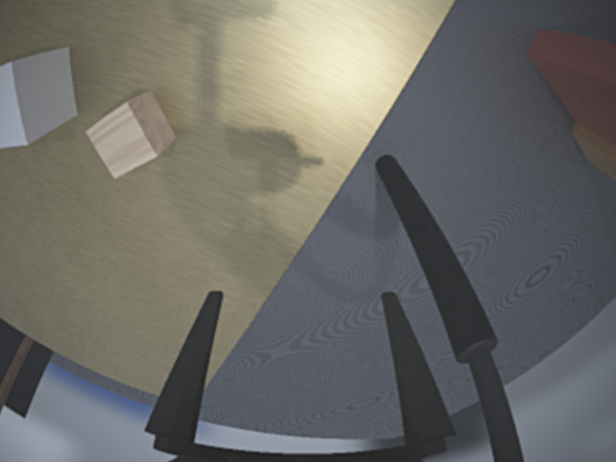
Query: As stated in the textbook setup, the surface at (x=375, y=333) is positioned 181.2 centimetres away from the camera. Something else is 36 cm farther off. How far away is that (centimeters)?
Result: 217.2
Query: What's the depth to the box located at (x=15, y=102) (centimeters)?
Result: 11.4
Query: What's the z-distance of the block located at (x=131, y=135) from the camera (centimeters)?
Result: 17.3
